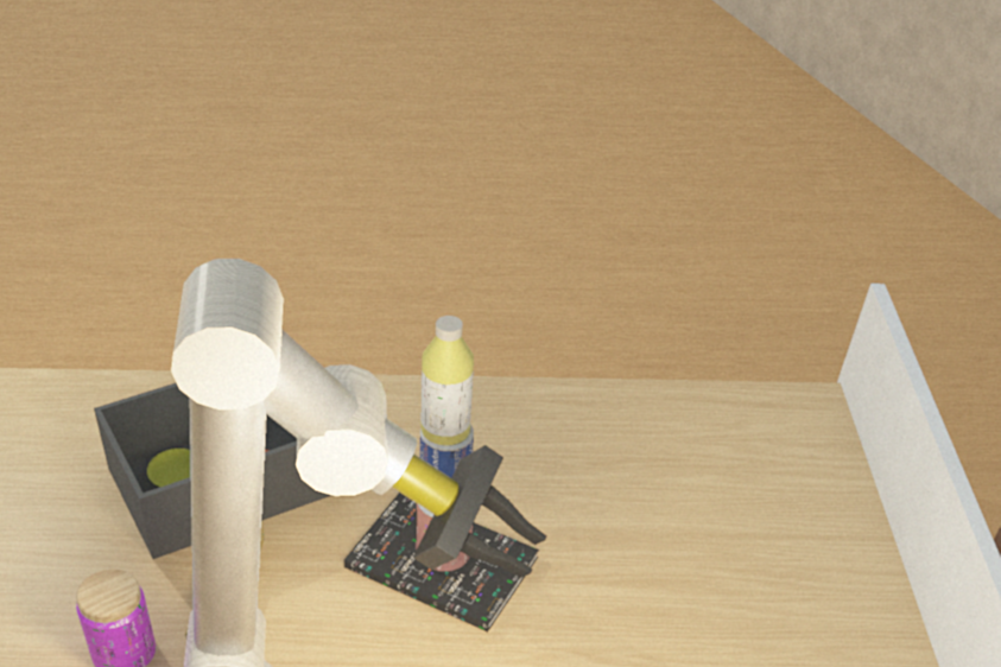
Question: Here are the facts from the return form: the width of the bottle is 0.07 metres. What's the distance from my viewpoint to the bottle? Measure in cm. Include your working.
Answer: Physical size = 7.0 cm (your figure)
Endpoints: (422, 380), (472, 380)
Apparent size = 472 - 422 = 50 px
Focal length ≈ 1200 px
Distance from the camera = focal length × physical size / apparent size = 1200 × 7.0 / 50 = 168.0 cm
